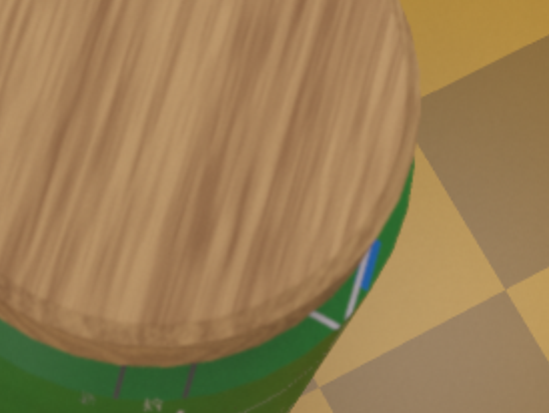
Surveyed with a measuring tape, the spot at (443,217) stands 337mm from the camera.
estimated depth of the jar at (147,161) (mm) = 178
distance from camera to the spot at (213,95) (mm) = 181
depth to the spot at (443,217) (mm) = 337
